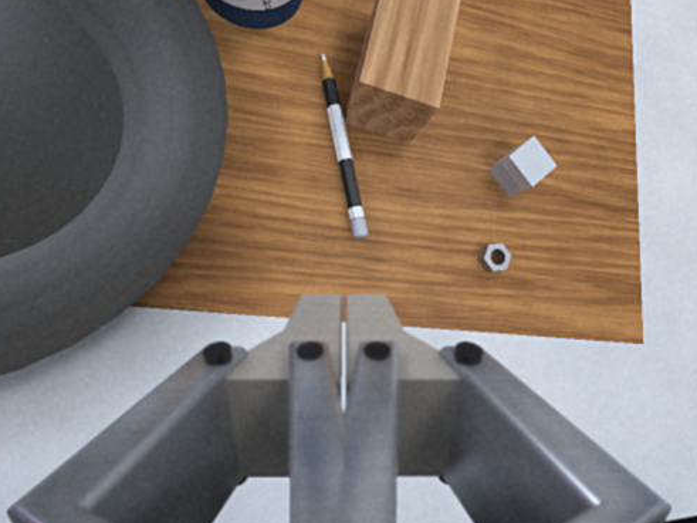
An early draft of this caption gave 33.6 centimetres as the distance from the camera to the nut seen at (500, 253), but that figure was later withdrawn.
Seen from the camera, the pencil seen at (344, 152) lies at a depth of 21.4 centimetres.
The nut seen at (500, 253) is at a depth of 23 centimetres.
